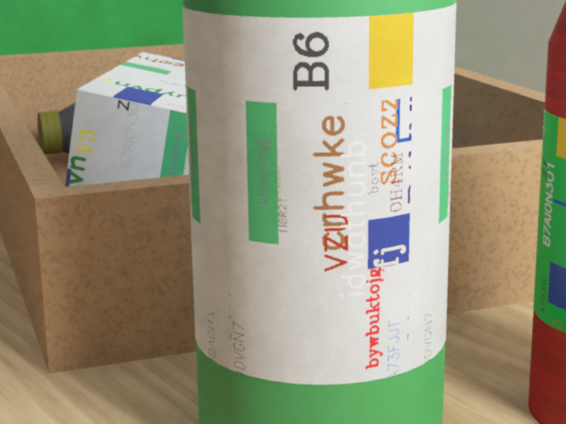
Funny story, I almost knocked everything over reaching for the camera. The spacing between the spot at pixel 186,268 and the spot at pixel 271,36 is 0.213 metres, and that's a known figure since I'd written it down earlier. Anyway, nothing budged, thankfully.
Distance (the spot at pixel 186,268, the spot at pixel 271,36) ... 0.213 metres
